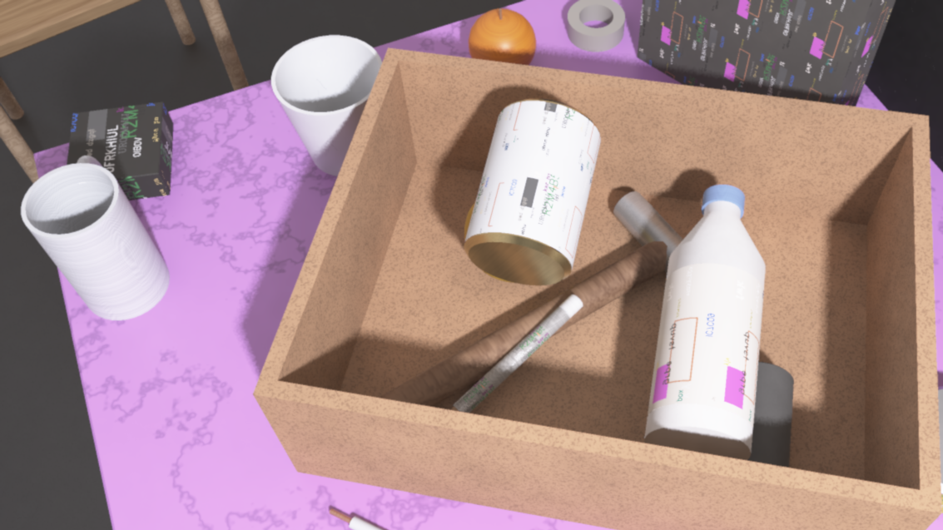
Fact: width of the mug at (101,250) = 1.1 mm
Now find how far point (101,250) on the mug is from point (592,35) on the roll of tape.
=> Roughly 461 mm.
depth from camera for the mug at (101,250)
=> Roughly 681 mm from the viewpoint.
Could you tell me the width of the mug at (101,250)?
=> It looks closer to 65 mm, so I'd double-check that 1.1 mm.
